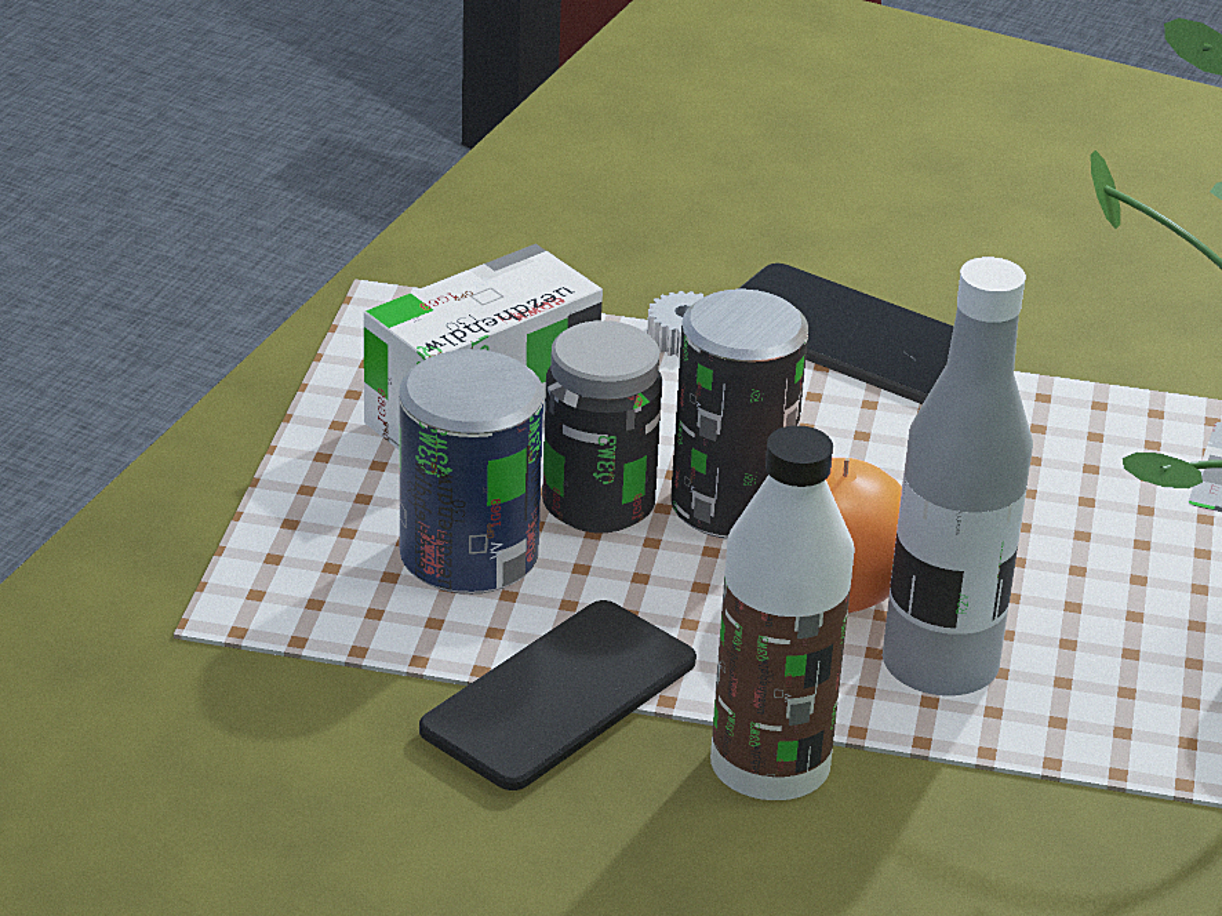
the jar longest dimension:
11 cm.
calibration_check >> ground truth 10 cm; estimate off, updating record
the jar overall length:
10 cm.
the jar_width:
5 cm.
